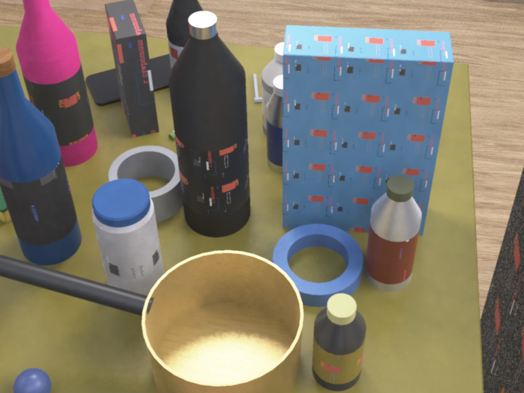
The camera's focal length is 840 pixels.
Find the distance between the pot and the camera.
I'd estimate 97.3 centimetres.
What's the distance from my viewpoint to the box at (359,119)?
Roughly 95.4 centimetres.
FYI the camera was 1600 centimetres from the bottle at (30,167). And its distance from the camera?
It looks closer to 93.2 centimetres, so I'd double-check that 1600 centimetres.
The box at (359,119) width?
18.2 centimetres or so.
